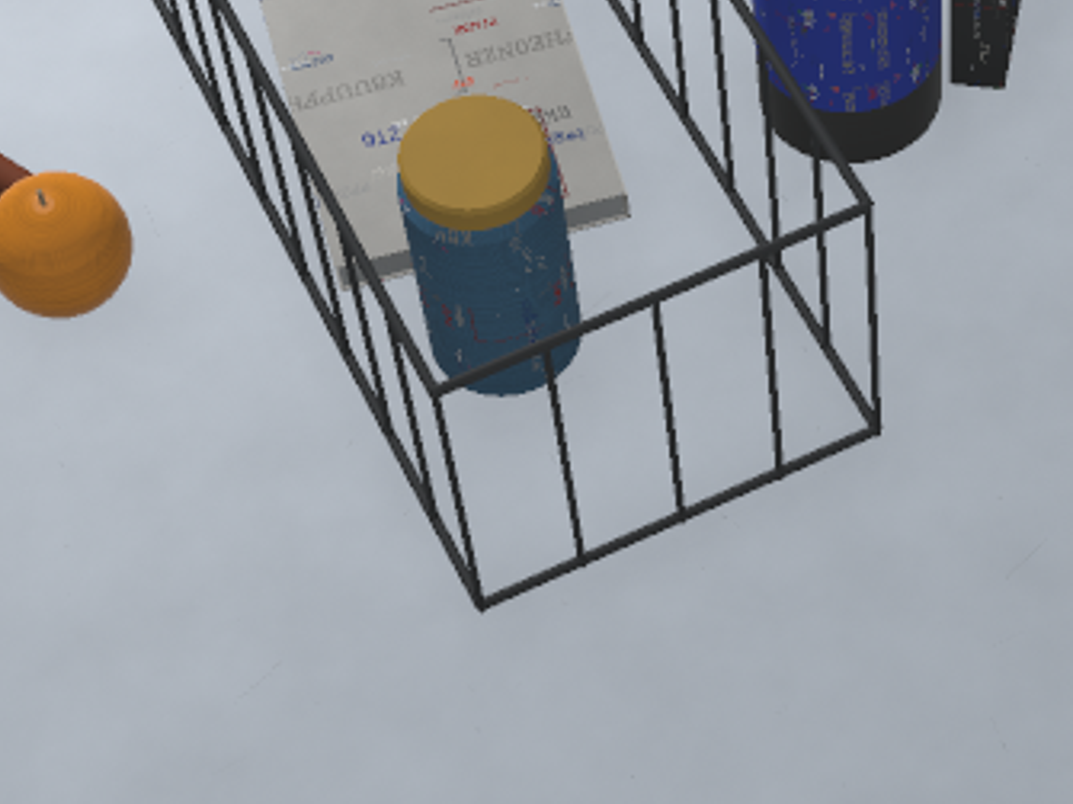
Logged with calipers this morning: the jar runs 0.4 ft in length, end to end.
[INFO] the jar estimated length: 0.4 ft
